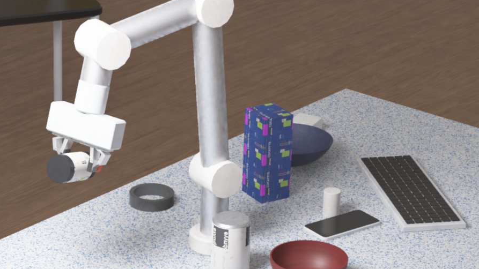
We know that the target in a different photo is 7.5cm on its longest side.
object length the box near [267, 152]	21cm
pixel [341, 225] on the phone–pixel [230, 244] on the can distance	34cm
